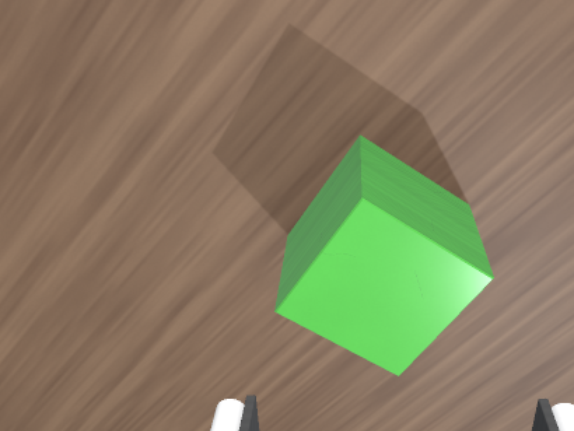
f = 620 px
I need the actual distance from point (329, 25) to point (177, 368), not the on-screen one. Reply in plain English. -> I'd say 18.1 centimetres.
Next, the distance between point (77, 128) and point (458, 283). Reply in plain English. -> My estimate is 15.7 centimetres.
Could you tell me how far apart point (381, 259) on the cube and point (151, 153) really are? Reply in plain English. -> The distance is about 10.6 centimetres.
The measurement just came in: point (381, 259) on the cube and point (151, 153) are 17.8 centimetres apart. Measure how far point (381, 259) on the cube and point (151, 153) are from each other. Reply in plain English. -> According to the information above, 17.8 centimetres.
